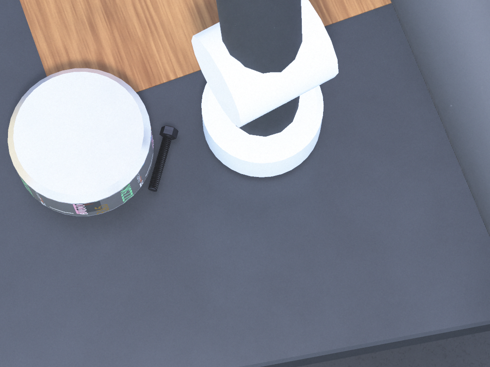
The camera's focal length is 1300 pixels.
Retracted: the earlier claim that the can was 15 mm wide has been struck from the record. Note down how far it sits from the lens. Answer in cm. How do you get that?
Actual span ≈ 8.4 cm
Opposite edges: (10, 155), (151, 128)
Span in pixels = √((151 − 10)² + (155 − 128)²) = 144 px
Depth = focal length × actual span ÷ span in pixels = 1300 × 8.4 ÷ 144 = 75.8 cm
